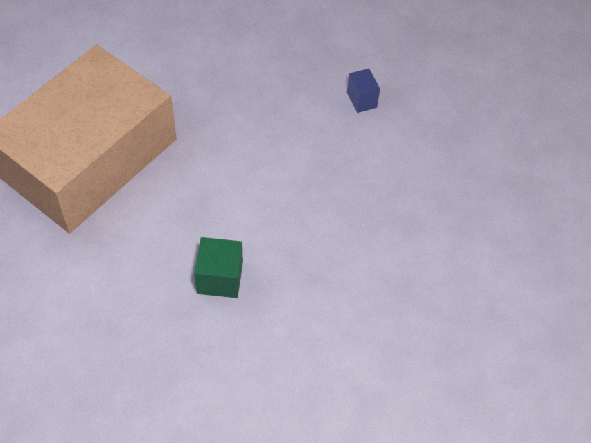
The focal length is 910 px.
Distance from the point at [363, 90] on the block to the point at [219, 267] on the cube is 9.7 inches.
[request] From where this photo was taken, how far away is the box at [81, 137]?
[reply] 31.8 inches from the camera.
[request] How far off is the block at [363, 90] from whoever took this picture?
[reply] 35.3 inches.
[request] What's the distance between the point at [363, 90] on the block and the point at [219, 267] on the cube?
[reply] It comes to 9.7 inches.
